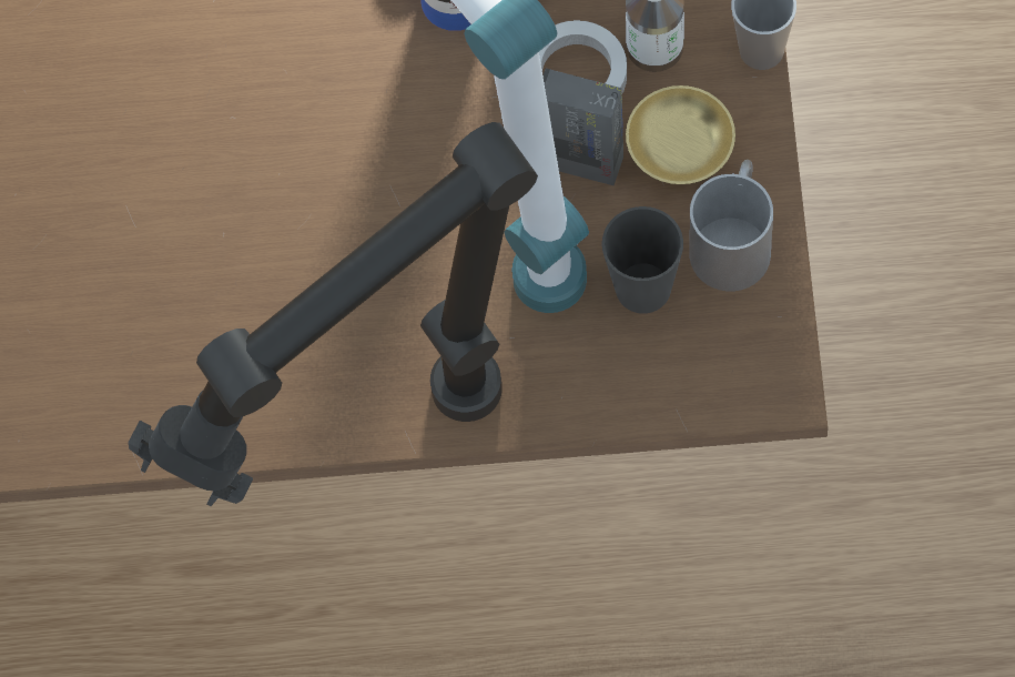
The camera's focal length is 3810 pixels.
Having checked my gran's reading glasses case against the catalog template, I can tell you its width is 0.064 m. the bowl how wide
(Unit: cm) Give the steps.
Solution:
Depth ≈ 407.6 cm
Endpoints: (626, 134), (734, 134)
Span in the image = 734 − 626 = 108 px
Physical span = depth × span in the image ÷ focal length = 407.6 × 108 ÷ 3810 = 11.6 cm
